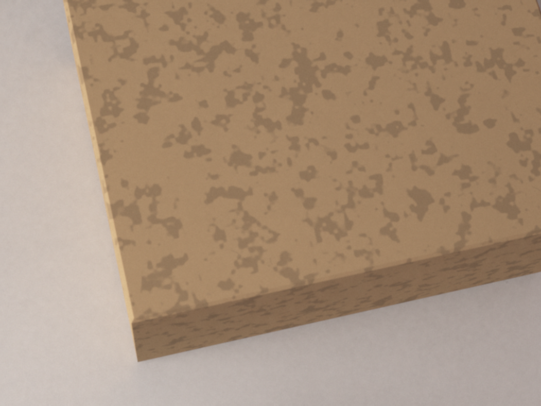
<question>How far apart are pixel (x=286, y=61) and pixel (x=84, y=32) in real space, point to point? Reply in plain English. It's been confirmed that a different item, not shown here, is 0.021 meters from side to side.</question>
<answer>approx 0.049 meters</answer>
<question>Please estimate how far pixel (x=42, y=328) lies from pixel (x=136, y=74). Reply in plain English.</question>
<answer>It's about 0.078 meters.</answer>
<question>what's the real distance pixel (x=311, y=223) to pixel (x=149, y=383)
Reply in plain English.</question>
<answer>I'd say 0.072 meters.</answer>
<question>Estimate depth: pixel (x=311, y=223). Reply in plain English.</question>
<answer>Roughly 0.244 meters.</answer>
